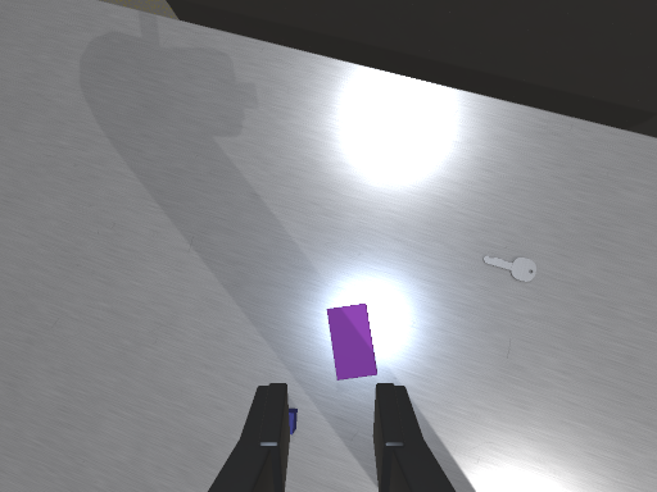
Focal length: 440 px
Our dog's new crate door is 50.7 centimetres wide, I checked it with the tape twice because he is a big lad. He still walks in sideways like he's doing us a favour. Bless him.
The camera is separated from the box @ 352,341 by 43.1 centimetres.
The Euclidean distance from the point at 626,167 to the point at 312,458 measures 44.2 centimetres.
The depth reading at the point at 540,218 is 45.7 centimetres.
